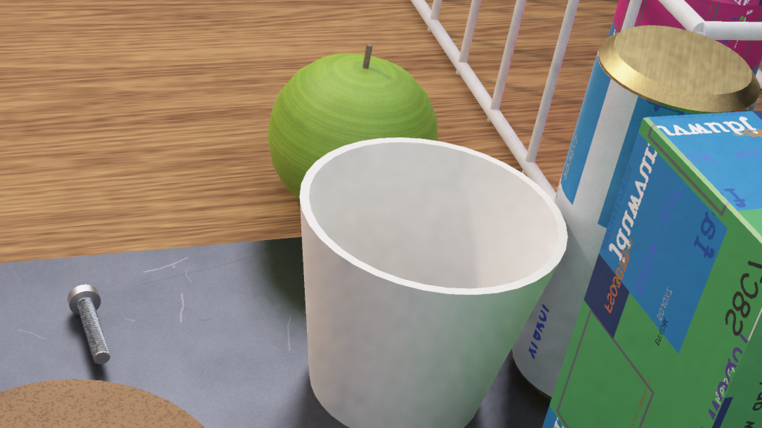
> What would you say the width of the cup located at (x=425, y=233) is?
8 cm.
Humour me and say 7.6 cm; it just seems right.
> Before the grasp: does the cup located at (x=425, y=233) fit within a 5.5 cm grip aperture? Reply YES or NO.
NO.
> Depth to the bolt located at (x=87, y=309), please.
47.8 cm.
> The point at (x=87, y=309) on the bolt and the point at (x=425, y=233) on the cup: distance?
12.5 cm.
